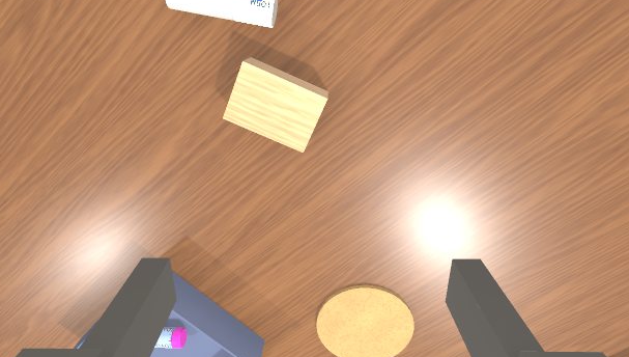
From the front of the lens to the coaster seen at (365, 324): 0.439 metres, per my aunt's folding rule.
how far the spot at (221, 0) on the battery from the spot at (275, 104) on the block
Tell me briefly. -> 0.089 metres
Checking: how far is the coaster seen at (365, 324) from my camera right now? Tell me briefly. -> The answer is 0.439 metres.
